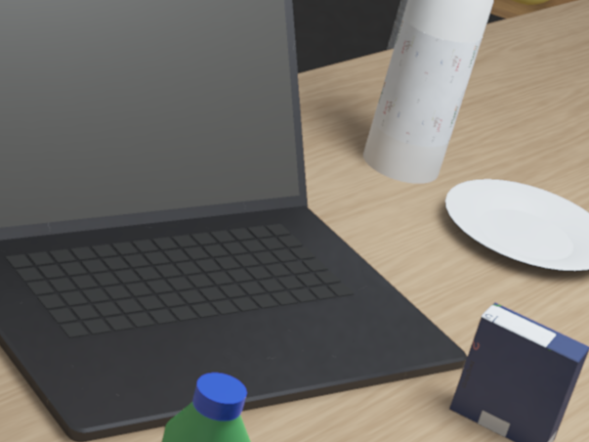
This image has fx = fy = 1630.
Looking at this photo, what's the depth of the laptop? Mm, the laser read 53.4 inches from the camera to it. 53.4 inches
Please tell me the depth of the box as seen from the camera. around 47.1 inches
